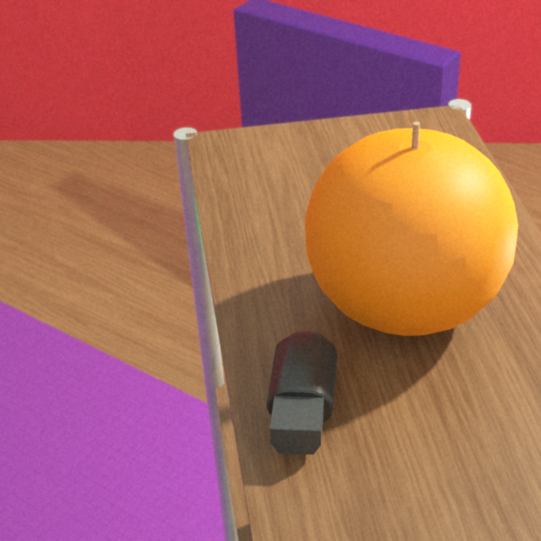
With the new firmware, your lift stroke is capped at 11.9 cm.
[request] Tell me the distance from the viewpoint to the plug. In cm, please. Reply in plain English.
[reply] Maybe 33.1cm.
